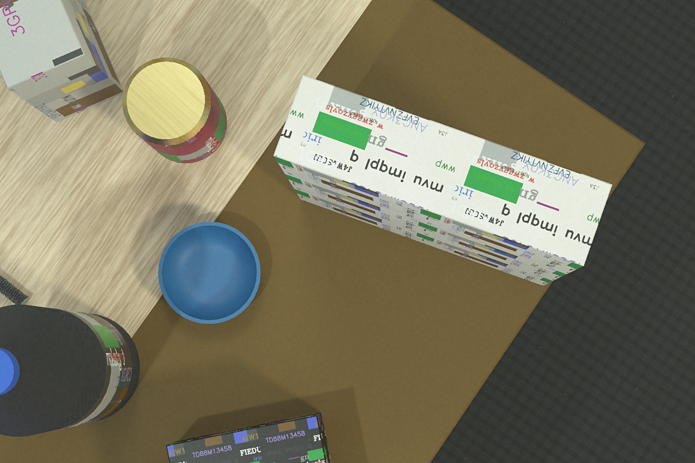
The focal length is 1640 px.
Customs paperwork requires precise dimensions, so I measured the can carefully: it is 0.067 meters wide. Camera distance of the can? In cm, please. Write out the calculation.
Physical size ≈ 6.7 cm (as stated)
Endpoints: (145, 140), (206, 79)
Apparent size = sqrt((206 - 145)^2 + (140 - 79)^2) = 86 px
Depth = focal length * physical size / apparent size = 1640 * 6.7 / 86 = 127.8 cm
